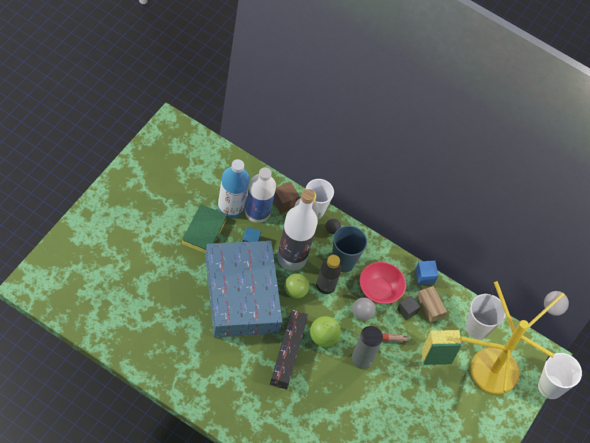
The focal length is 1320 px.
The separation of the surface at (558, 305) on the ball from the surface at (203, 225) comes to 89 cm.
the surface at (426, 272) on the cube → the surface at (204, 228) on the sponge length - 56 cm
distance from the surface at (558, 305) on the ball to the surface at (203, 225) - 89 cm
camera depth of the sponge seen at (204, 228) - 329 cm
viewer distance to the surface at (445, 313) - 325 cm
